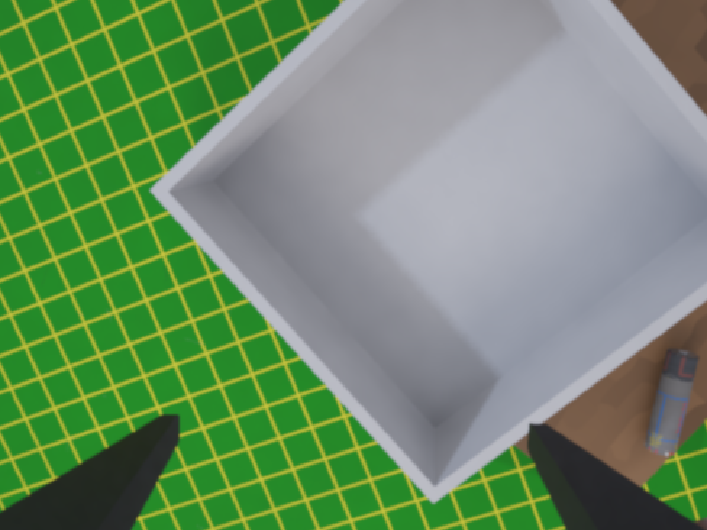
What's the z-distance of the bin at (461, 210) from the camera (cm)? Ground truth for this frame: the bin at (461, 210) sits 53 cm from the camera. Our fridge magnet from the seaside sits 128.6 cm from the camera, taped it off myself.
Depth: 53 cm.
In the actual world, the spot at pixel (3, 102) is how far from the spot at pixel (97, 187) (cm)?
It comes to 9.7 cm.
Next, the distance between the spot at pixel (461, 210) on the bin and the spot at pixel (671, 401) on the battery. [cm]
I get 20.5 cm.
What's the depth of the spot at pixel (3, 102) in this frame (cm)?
It's 55.9 cm away.
